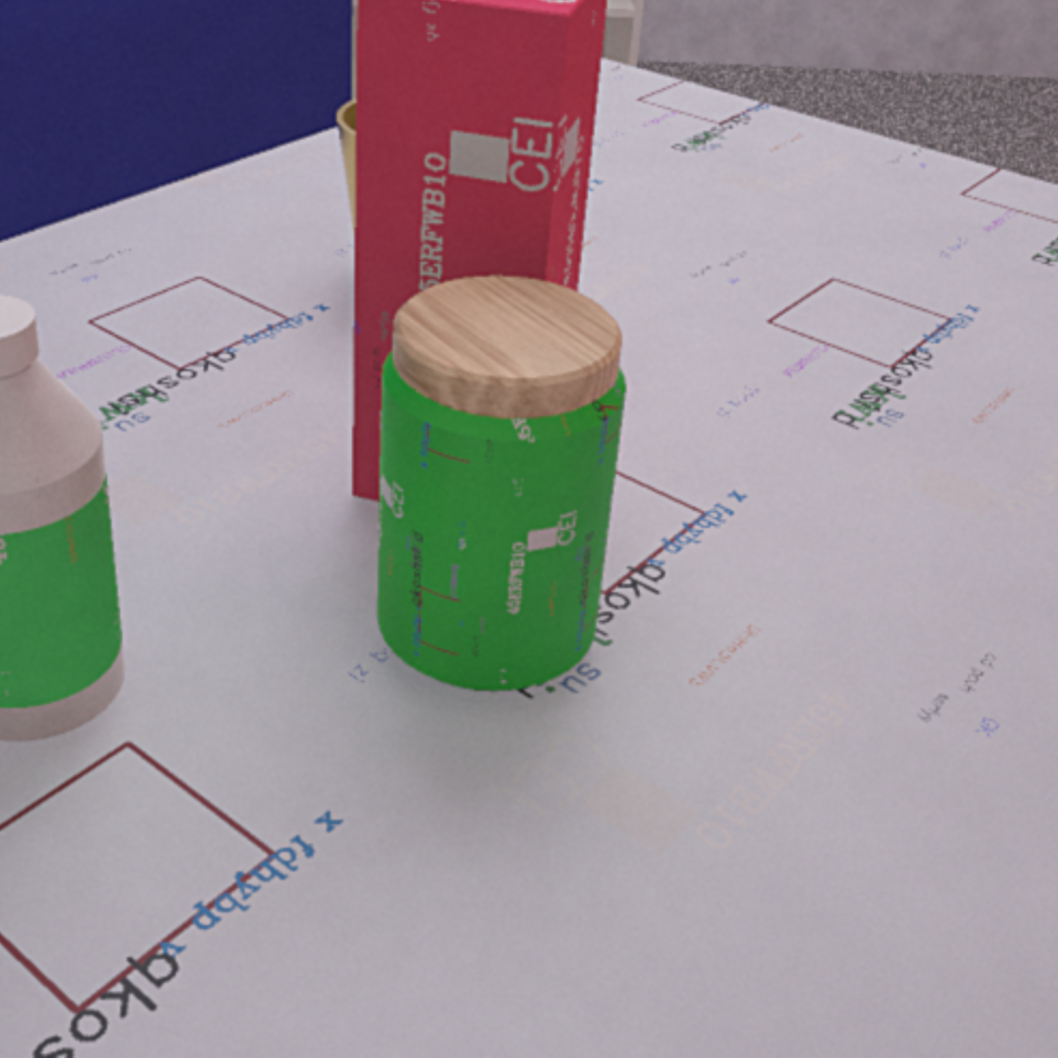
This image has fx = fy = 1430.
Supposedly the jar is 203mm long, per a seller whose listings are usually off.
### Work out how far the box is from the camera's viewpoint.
Approx. 516mm

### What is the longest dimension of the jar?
Approx. 144mm

